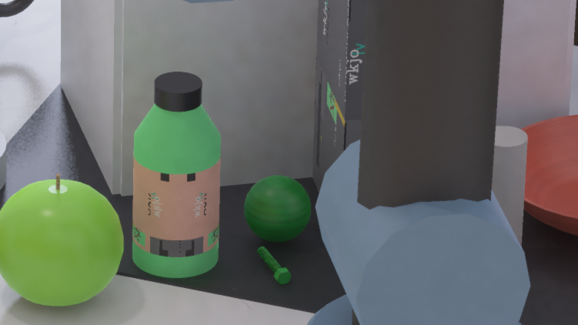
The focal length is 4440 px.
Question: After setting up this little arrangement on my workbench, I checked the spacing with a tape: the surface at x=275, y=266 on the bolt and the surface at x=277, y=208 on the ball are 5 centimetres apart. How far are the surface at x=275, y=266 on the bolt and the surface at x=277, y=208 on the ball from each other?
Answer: 5 centimetres

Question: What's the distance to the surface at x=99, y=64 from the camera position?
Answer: 361 centimetres

